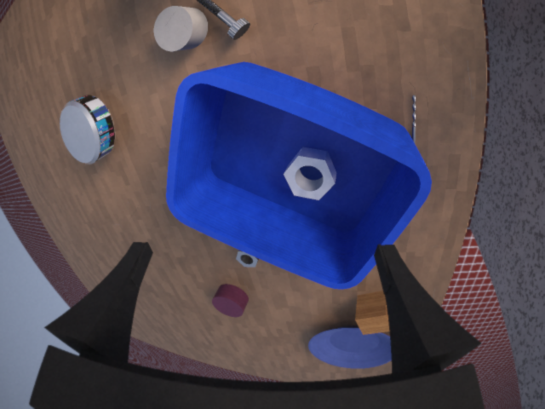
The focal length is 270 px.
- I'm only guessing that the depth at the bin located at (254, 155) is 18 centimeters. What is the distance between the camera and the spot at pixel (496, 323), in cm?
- Roughly 111.4 cm from the viewpoint.
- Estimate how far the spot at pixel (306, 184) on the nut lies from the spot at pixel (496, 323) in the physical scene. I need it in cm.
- It's about 174.2 cm.
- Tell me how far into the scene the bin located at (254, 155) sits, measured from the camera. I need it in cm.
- The camera is 25 cm from the bin located at (254, 155).
